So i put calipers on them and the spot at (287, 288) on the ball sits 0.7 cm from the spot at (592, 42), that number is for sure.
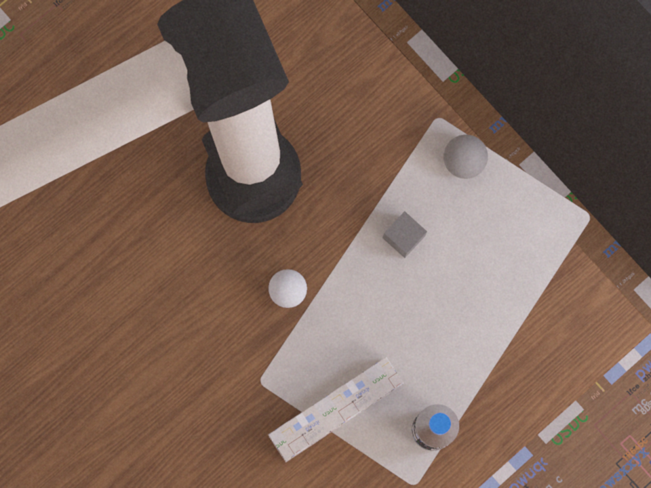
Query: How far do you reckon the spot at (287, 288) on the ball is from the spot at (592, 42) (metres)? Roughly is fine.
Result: It looks closer to 0.7 m, so I'd double-check that 0.7 cm.
